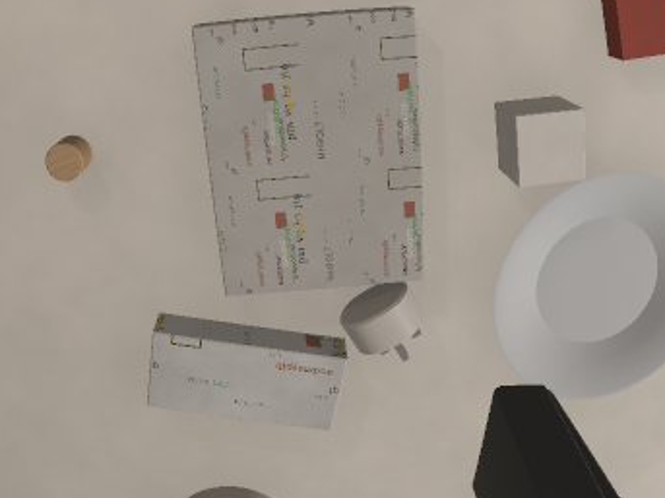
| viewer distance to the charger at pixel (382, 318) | 398 millimetres. |
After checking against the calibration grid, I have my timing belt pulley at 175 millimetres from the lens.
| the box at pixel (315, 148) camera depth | 372 millimetres. |
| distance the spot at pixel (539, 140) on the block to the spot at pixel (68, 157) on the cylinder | 255 millimetres. |
